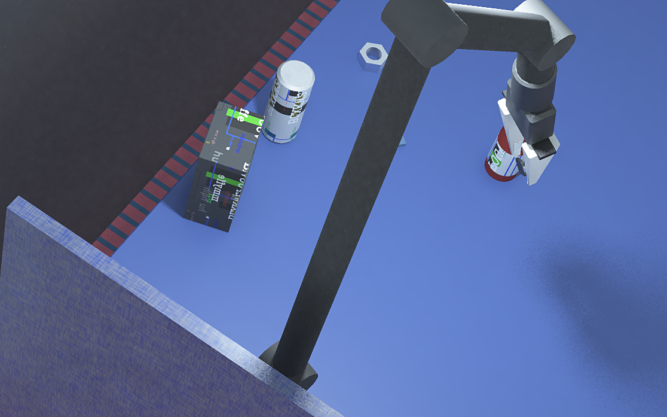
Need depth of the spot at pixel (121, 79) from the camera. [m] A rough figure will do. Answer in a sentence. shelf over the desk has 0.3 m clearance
That's 2.9 m.
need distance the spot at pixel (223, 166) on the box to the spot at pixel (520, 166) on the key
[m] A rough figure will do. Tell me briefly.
About 0.4 m apart.
